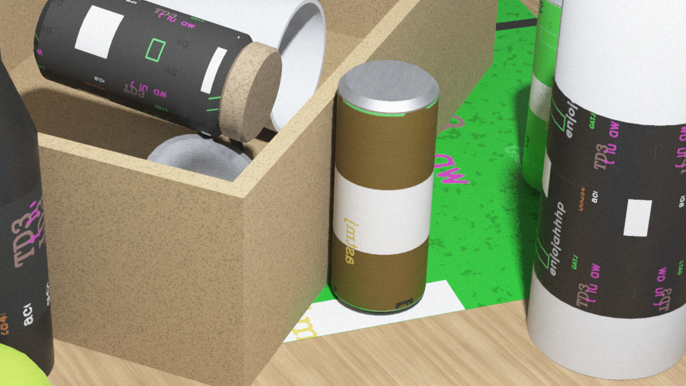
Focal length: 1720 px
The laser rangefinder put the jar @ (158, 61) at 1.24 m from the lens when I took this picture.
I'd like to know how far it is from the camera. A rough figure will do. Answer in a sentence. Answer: It's 1.24 m away.
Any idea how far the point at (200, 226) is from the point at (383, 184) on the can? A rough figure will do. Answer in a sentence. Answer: It comes to 0.14 m.
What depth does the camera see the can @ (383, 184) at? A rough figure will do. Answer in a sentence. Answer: It's 1.17 m away.
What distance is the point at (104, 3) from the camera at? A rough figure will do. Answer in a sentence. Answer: It's 1.26 m away.
